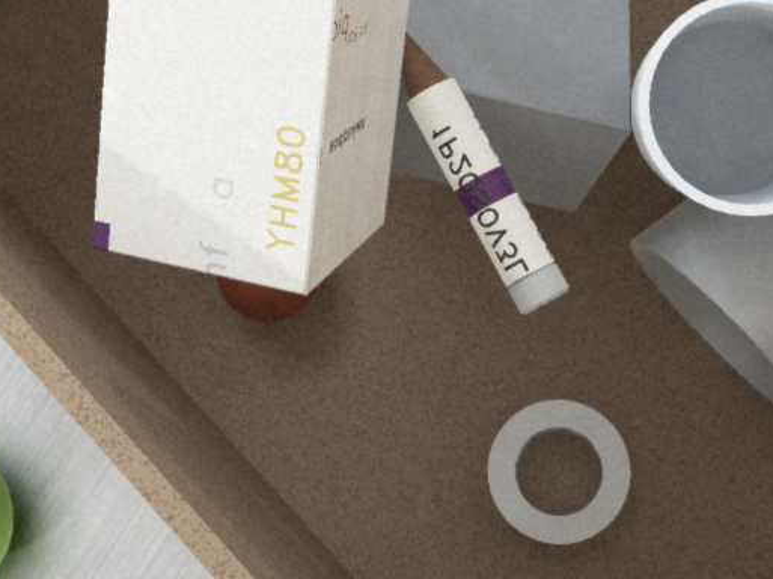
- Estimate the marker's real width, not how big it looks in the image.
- About 16 mm across.
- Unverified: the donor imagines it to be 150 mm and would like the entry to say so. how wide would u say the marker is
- roughly 16 mm
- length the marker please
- It comes to about 93 mm.
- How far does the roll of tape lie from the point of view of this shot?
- It's 699 mm away.
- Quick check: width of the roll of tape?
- I'd put it at 51 mm.
